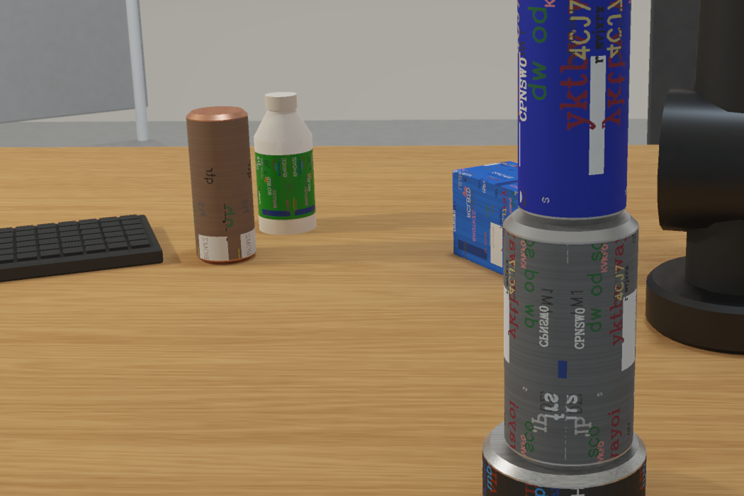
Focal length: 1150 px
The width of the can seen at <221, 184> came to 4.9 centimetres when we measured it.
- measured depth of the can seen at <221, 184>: 94.7 centimetres
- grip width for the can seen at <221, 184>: 4.9 centimetres
